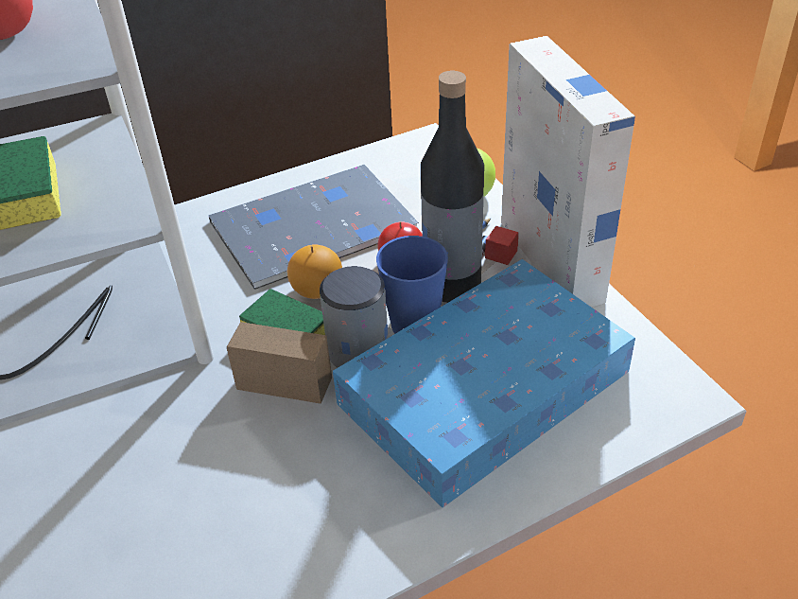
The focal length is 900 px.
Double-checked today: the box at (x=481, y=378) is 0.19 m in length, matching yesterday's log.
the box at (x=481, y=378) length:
0.19 m
